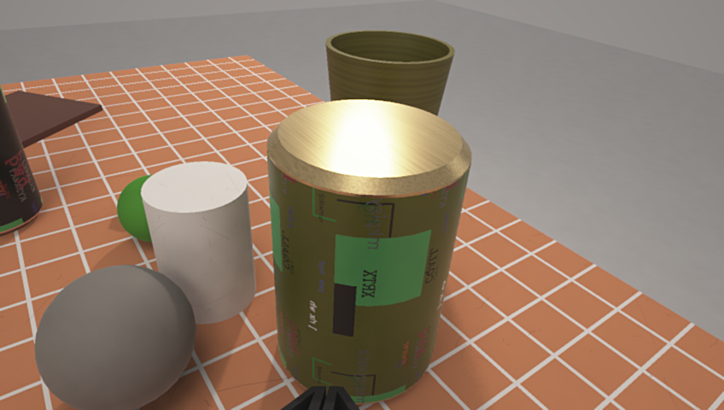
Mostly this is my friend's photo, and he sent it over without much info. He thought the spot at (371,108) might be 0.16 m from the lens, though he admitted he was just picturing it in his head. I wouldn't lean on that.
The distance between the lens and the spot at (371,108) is 0.19 m.
